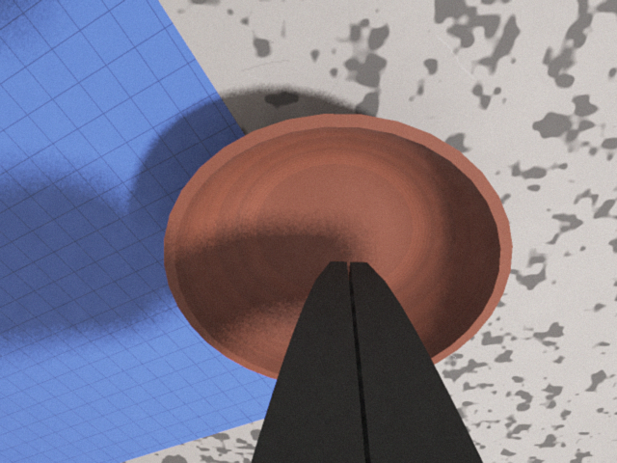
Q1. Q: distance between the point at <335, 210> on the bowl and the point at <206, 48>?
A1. 57 mm

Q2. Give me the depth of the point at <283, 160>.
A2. 131 mm or so.

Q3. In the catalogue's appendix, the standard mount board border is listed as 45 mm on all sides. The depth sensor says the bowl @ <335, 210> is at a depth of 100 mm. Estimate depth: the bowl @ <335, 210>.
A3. The camera is 100 mm from the bowl @ <335, 210>.

